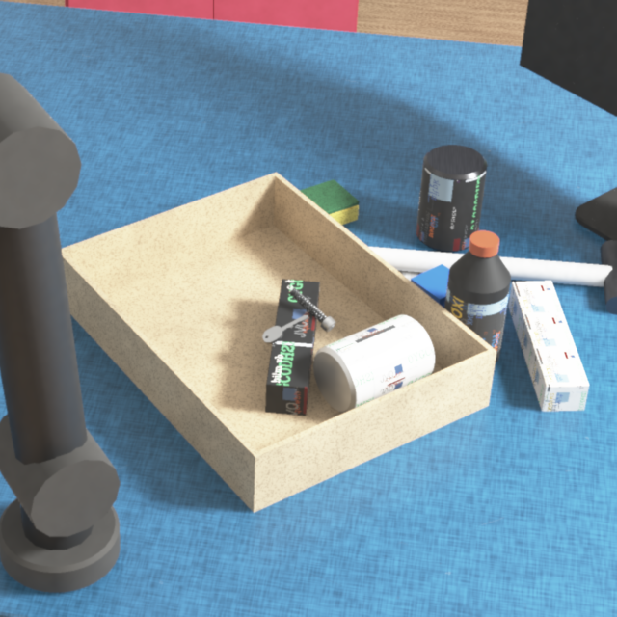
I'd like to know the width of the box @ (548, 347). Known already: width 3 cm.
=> 3 cm
